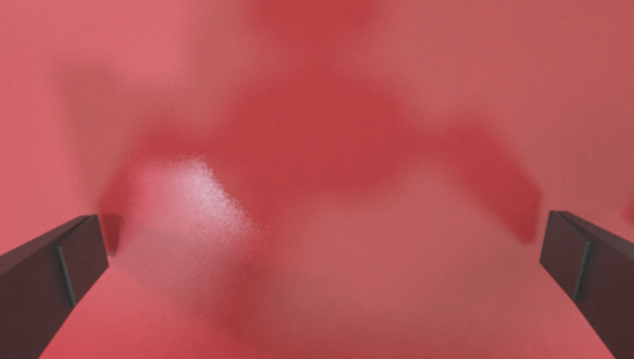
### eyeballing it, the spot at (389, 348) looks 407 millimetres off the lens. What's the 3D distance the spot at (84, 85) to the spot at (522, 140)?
Around 100 millimetres.

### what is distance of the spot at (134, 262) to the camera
I'd say 112 millimetres.

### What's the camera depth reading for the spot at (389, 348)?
Roughly 122 millimetres from the viewpoint.

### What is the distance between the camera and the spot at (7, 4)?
The camera is 91 millimetres from the spot at (7, 4).

